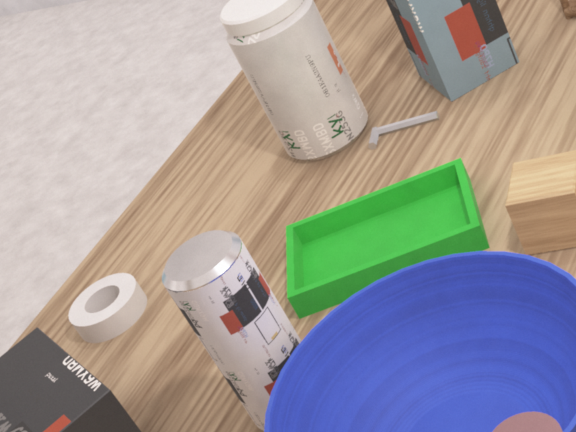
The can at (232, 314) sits 0.657 m from the camera.
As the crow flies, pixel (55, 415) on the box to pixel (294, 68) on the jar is 0.354 m.
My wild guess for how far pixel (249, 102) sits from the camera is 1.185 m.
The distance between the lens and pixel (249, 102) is 1.124 m.
